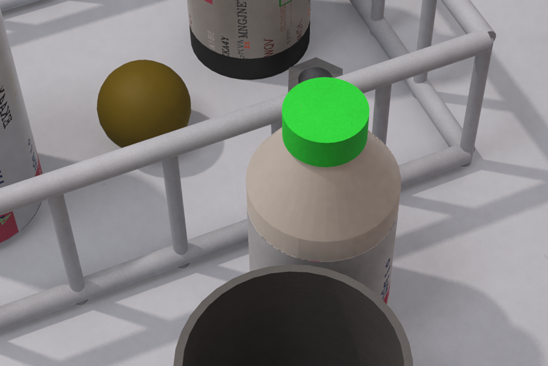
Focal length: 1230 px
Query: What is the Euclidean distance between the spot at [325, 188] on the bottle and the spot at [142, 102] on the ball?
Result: Around 14 centimeters.
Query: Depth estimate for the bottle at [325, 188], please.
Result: I'd estimate 43 centimeters.
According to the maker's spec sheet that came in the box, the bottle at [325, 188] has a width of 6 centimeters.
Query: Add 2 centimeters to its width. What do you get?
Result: It works out to 8 centimeters.
